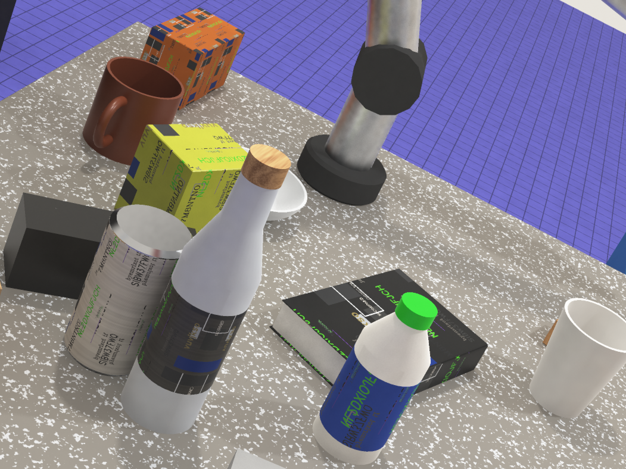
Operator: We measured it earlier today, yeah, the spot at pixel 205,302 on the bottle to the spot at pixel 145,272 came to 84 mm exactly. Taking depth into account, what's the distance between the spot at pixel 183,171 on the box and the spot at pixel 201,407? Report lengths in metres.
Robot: 0.322
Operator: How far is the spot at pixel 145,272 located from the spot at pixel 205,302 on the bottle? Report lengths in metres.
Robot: 0.084
